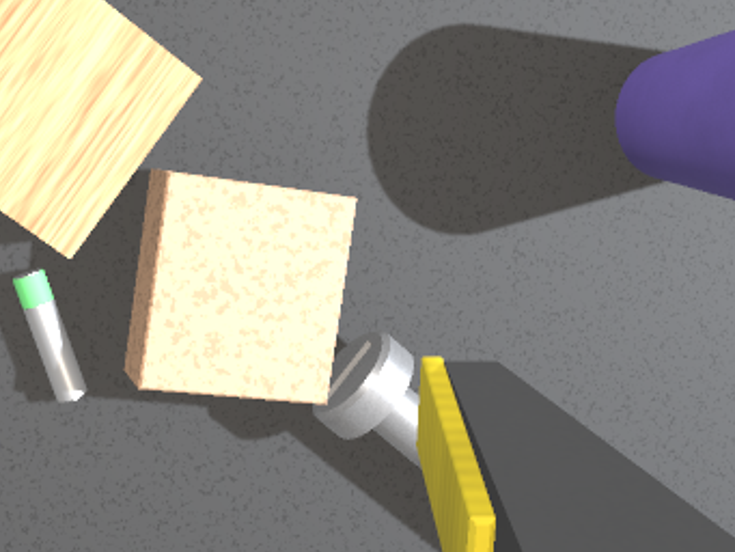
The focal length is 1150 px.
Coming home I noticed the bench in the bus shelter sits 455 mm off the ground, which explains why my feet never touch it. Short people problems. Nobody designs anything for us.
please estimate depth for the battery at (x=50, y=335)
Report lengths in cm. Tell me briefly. Close to 36.6 cm.
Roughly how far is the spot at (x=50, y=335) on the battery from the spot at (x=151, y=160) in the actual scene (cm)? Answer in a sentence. The distance is about 6.8 cm.
